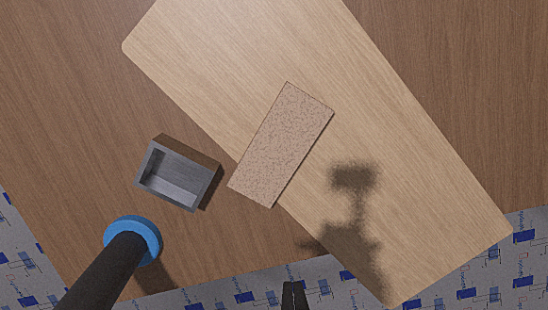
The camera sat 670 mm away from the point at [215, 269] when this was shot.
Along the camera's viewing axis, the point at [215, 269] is 670 mm out.
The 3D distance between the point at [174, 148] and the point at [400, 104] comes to 412 mm.
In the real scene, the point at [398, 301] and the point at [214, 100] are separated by 608 mm, point to point.
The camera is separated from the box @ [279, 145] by 557 mm.
